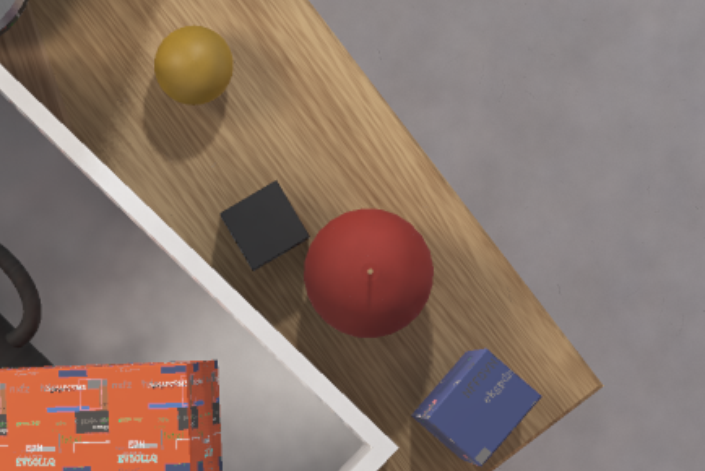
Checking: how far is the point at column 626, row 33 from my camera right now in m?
3.18
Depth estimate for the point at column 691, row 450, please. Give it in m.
3.17
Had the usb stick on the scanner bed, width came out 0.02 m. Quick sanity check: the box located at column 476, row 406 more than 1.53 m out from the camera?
Yes.
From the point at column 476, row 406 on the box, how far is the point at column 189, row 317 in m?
0.25
